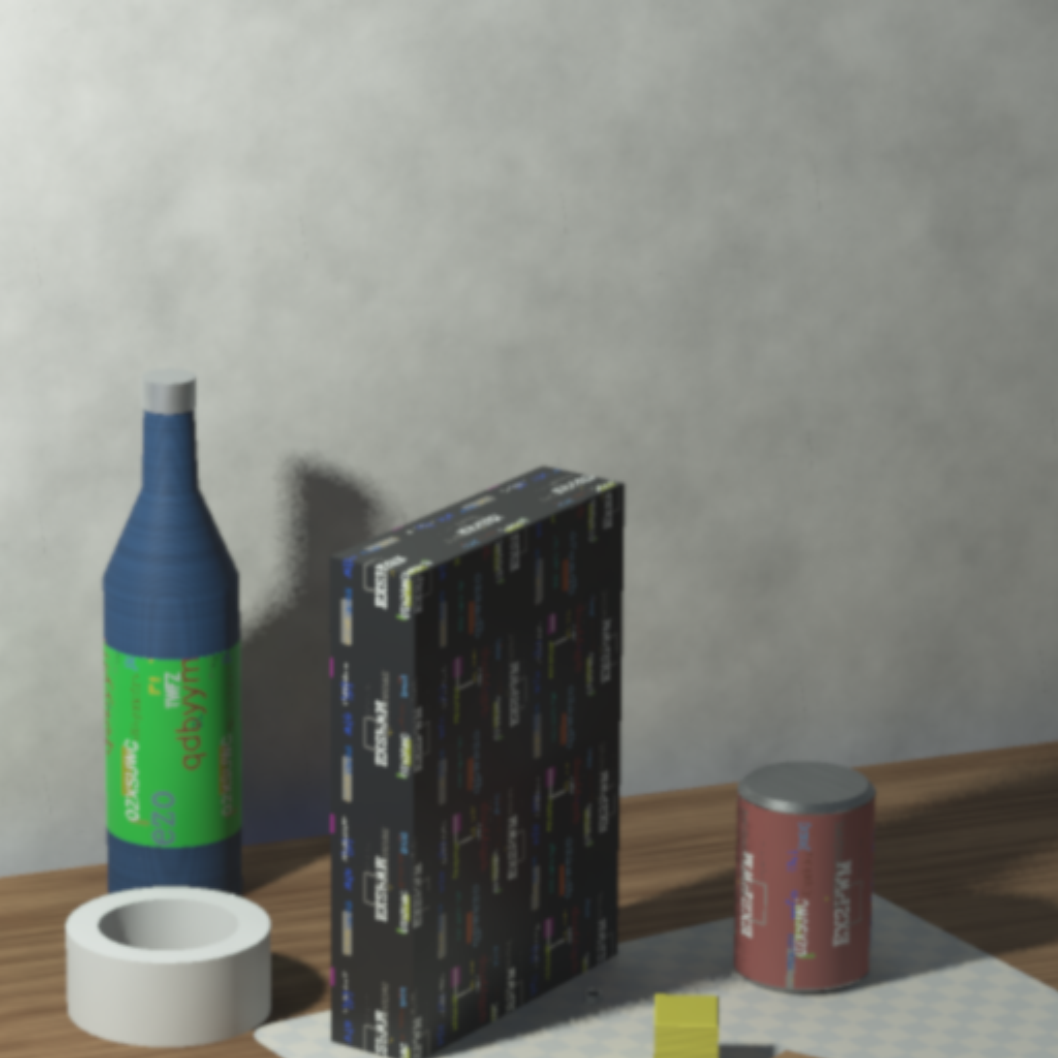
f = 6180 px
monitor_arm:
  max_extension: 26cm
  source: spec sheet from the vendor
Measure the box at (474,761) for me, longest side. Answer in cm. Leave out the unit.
29
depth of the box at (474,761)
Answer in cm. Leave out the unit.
323
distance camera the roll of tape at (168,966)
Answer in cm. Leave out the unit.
326
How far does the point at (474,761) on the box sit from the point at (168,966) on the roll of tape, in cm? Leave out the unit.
19
